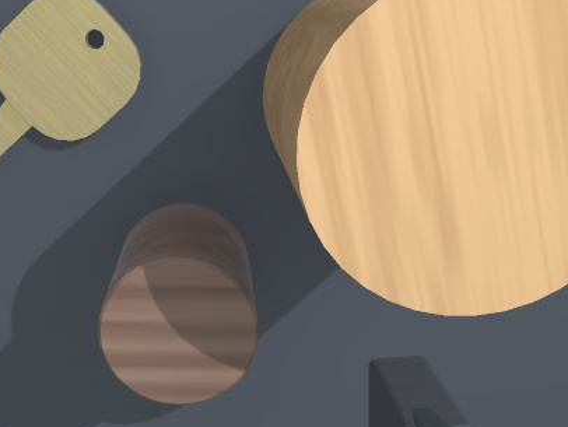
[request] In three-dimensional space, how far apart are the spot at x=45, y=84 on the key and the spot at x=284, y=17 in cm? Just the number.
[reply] 5.2
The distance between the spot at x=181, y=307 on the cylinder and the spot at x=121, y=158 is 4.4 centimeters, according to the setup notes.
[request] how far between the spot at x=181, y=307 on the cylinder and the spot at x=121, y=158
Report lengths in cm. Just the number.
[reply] 4.4
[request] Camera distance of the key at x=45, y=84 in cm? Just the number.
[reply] 14.6
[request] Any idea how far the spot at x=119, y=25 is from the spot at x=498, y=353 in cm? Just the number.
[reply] 11.6
